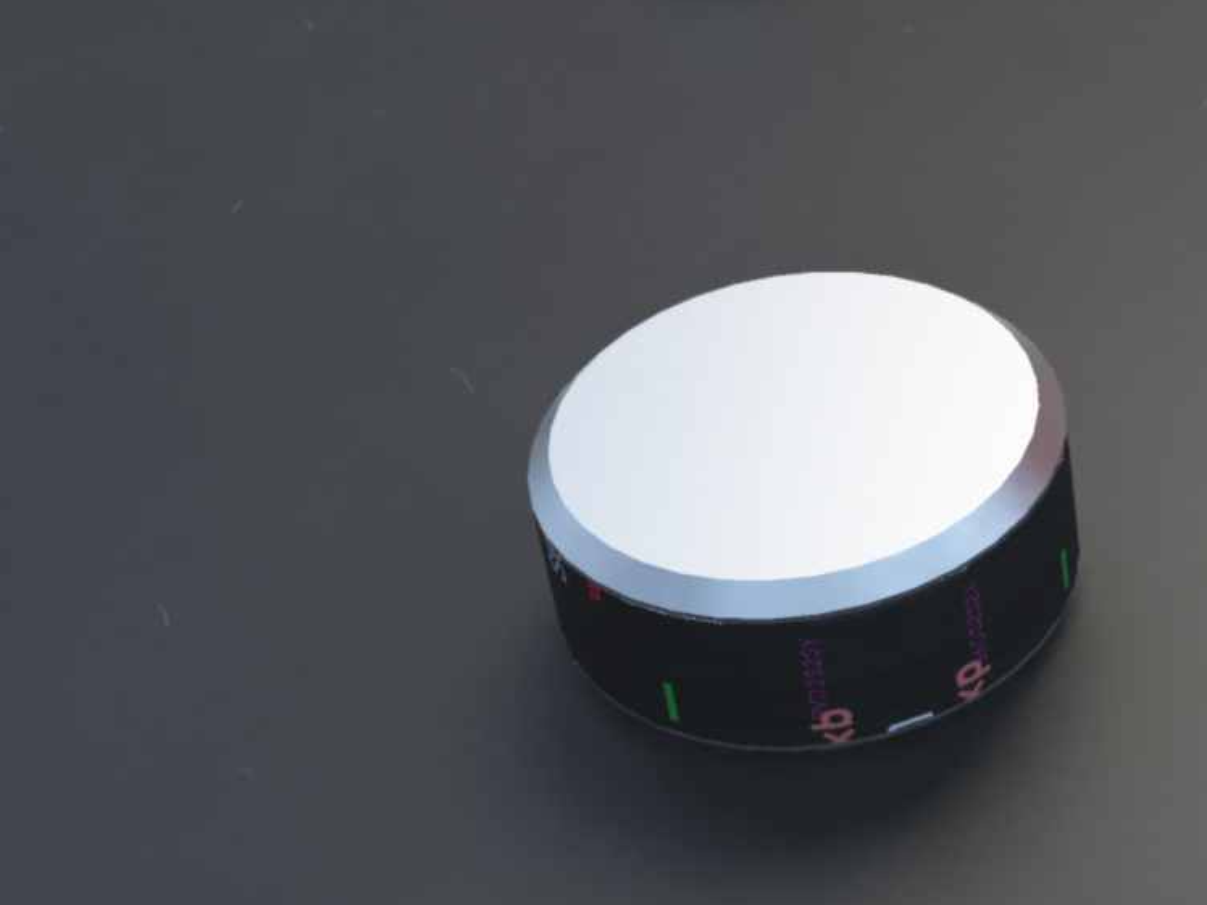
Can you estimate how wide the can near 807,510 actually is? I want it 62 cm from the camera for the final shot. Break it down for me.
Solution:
Depth ≈ 48.6 cm
Edge pixels: (540, 539), (1071, 485)
Size in the image = √((1071 - 540)² + (539 - 485)²) = 534 px
Focal length ≈ 3170 px
True size = depth · size in the image / focal length = 48.6 · 534 / 3170 = 8.2 cm
